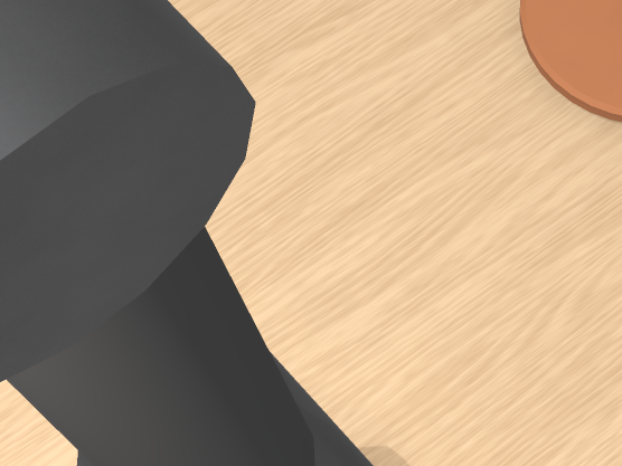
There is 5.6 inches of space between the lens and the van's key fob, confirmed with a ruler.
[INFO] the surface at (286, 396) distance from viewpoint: 30.1 inches
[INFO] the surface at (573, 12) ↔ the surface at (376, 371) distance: 9.9 inches
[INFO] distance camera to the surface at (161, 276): 21.4 inches
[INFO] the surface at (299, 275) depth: 42.2 inches
